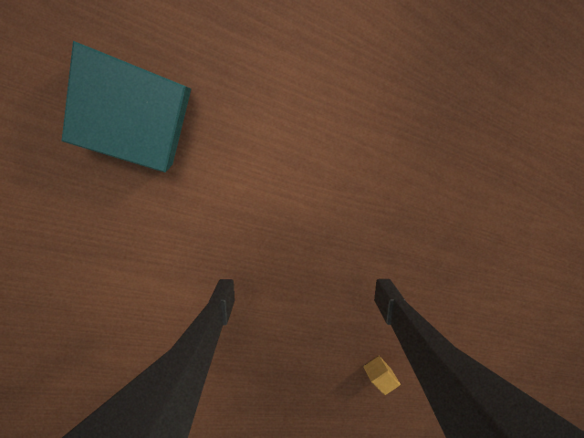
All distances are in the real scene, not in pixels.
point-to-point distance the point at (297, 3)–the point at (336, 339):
0.282 meters
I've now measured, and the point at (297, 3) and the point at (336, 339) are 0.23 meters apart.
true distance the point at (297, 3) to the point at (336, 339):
0.23 meters
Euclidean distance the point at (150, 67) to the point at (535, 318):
0.387 meters
